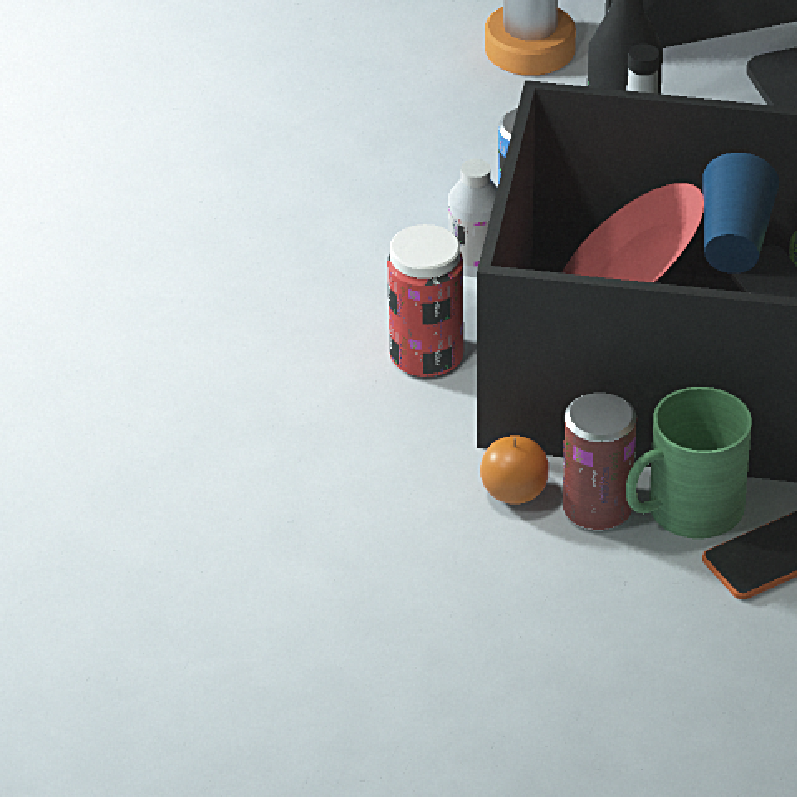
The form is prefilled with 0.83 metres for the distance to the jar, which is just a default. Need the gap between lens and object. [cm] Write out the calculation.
Actual span ≈ 7.0 cm
Edges: (389, 300), (462, 300)
Span in the image = 462 - 389 = 73 px
Focal length ≈ 3140 px
Depth = focal length * actual span / span in the image = 3140 * 7.0 / 73 = 301.1 cm
